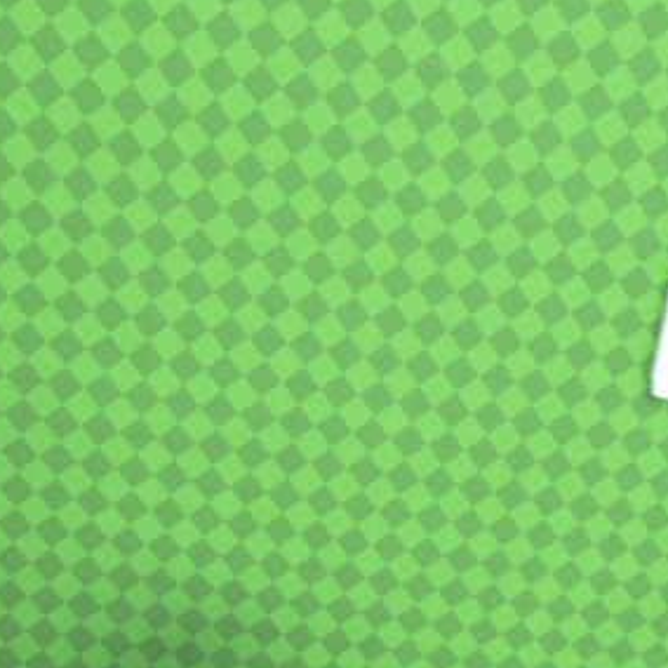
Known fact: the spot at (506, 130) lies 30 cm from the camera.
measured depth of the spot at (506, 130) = 30 cm.
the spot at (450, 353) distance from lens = 31 cm.
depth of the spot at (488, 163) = 30 cm.
